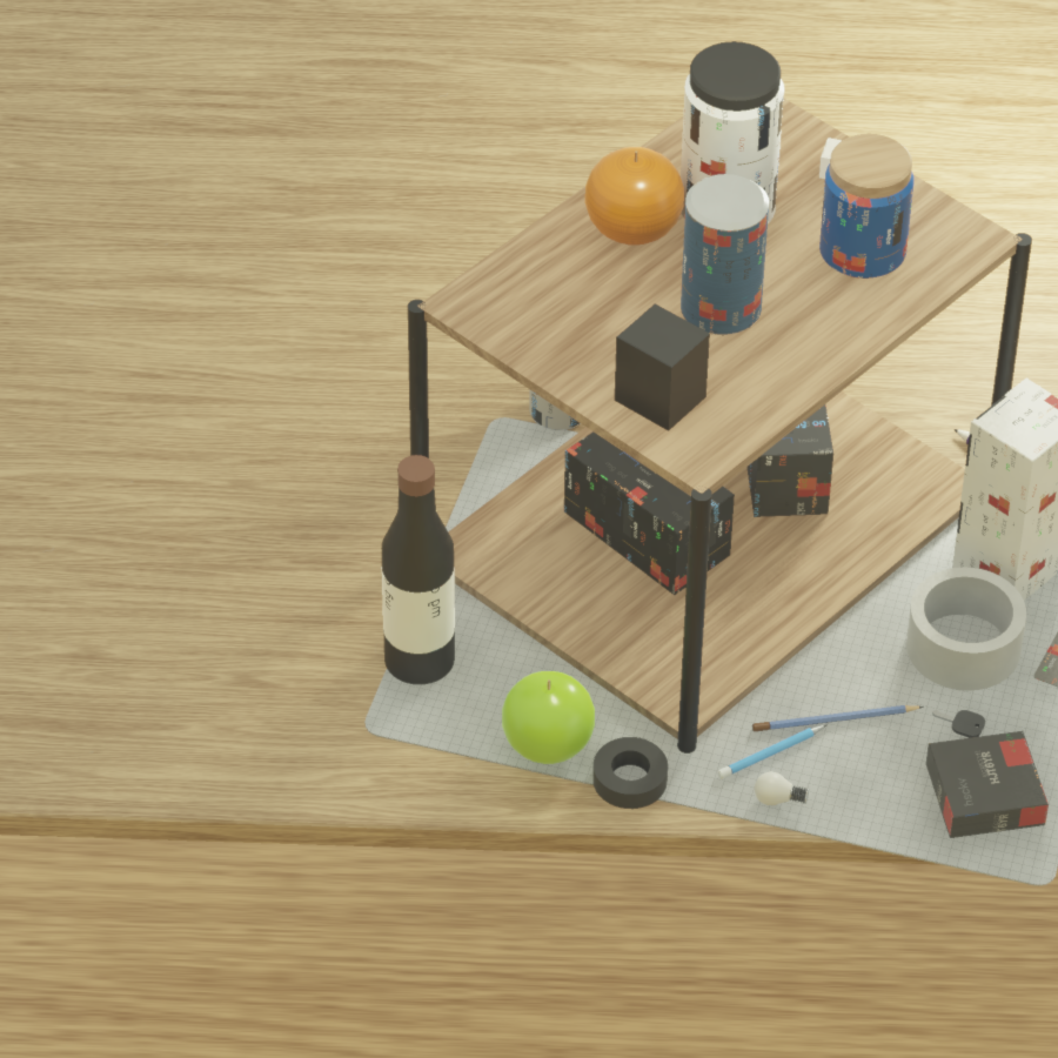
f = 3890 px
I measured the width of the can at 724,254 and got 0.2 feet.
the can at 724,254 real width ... 0.2 feet
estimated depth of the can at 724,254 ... 9.5 feet
